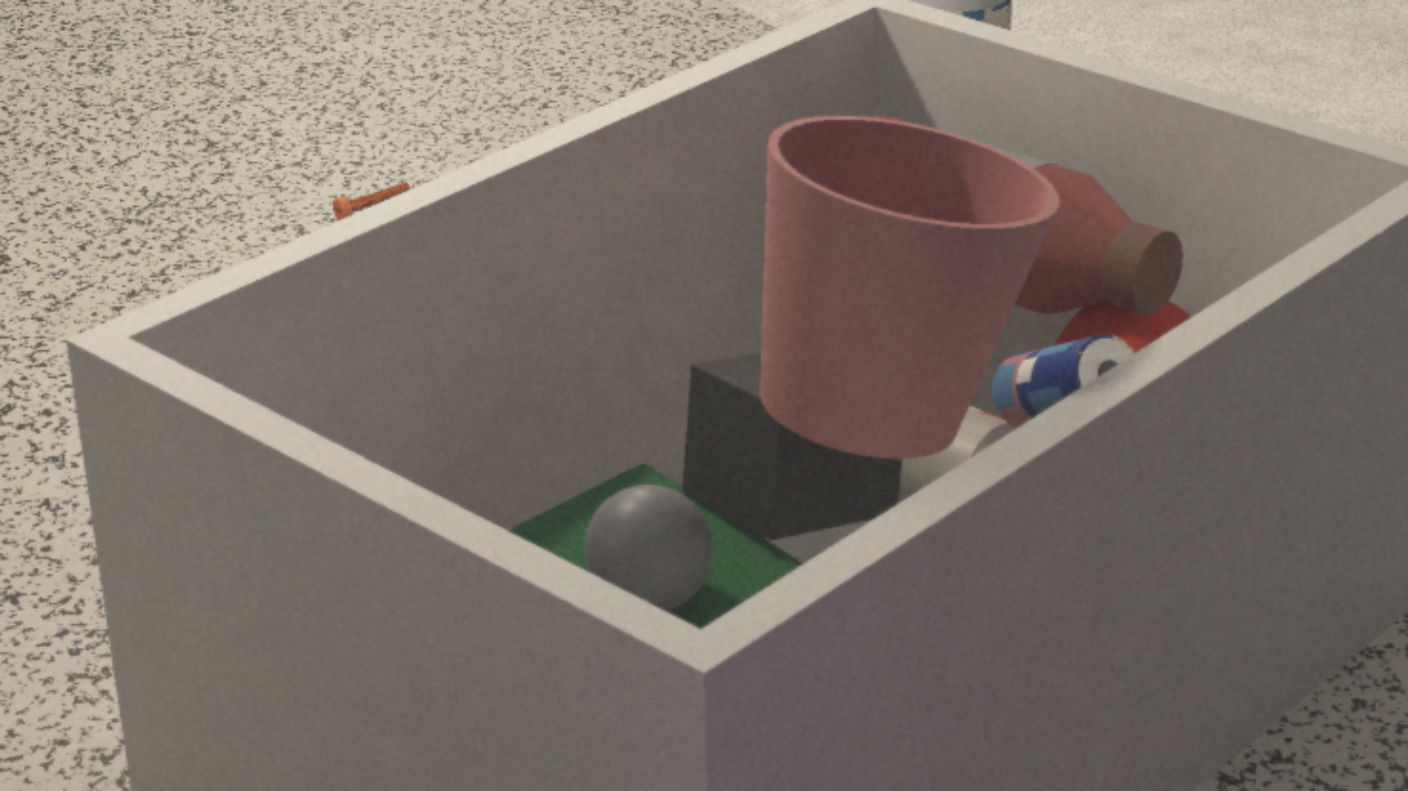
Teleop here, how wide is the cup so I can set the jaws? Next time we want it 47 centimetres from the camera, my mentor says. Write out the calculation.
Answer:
Distance: about 81.2 cm
Edges: (766, 259), (1006, 319)
Apparent span = sqrt((1006 - 766)^2 + (319 - 259)^2) = 247 px
Focal length: about 2690 px
True span = distance * apparent span / focal length = 81.2 * 247 / 2690 = 7.5 cm
